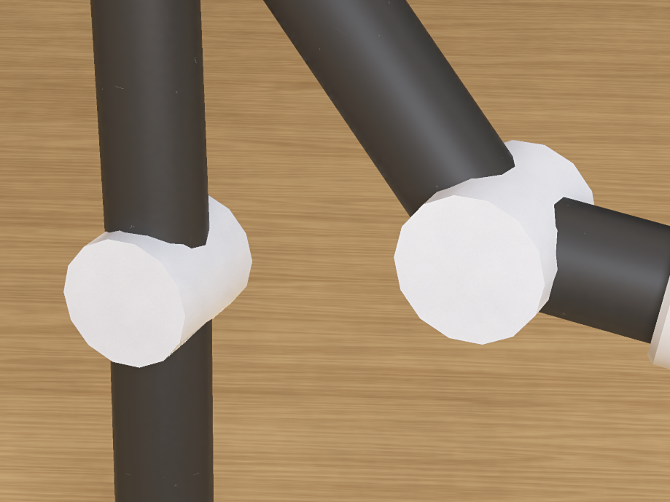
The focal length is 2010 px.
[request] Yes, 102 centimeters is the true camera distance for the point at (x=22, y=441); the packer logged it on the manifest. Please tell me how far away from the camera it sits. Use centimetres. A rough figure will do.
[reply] That's 102 centimeters.
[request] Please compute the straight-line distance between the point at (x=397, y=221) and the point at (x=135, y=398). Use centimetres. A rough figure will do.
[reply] It comes to 51 centimeters.
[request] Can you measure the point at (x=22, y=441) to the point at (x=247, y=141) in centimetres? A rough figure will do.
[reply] I get 44 centimeters.
